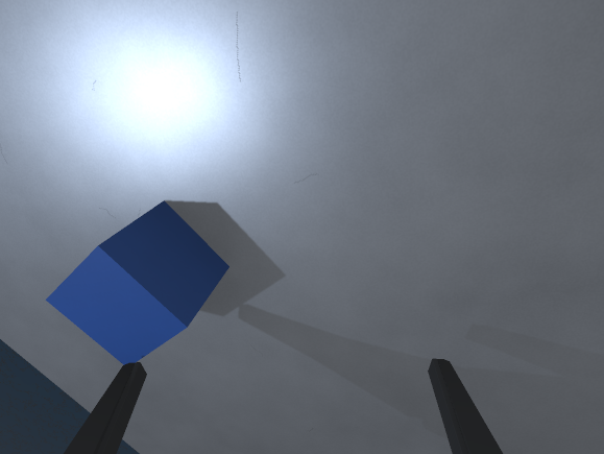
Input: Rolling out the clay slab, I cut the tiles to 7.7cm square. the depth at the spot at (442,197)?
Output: 11.8cm
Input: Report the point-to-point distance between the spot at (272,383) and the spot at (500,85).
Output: 15.9cm
